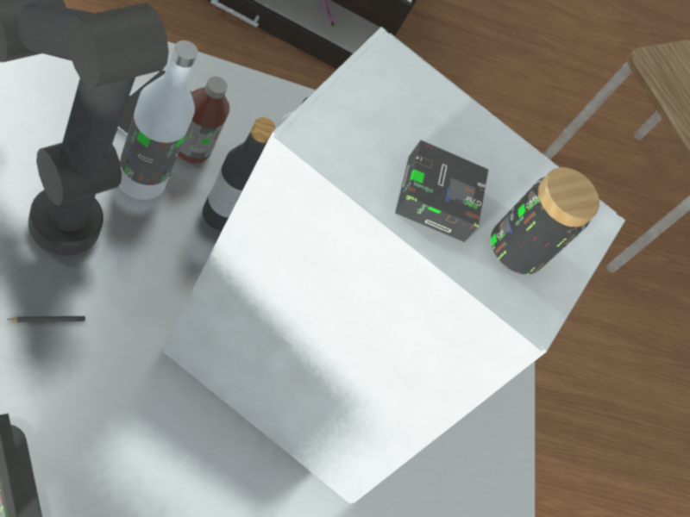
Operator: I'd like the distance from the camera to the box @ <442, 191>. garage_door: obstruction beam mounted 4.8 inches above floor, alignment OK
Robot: 39.1 inches.
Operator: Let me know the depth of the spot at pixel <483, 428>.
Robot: 60.4 inches.
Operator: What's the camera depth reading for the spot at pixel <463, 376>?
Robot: 42.3 inches.
